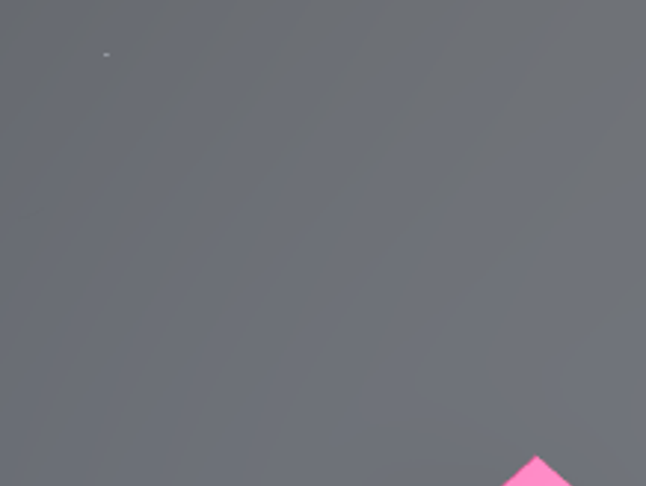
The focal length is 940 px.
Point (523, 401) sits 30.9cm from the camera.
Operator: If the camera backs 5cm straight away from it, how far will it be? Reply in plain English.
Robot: It works out to 35.9cm.
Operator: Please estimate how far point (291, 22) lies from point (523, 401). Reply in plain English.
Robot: It comes to 19.6cm.
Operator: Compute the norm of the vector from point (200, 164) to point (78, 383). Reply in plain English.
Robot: Straight line: 10.4cm.
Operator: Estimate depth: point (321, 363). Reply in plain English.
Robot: Depth: 31.1cm.
